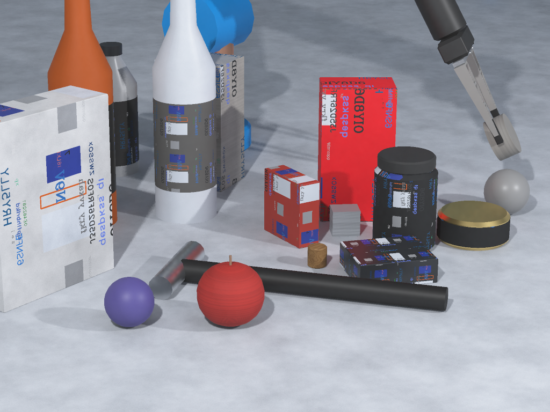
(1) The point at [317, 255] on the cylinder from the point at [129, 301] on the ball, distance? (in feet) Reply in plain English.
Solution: A string stretched from the point at [317, 255] on the cylinder to the point at [129, 301] on the ball would measure 0.9 ft.
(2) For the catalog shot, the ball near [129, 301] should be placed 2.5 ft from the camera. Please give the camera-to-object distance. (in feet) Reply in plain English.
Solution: The ball near [129, 301] is at a depth of 4.5 ft.
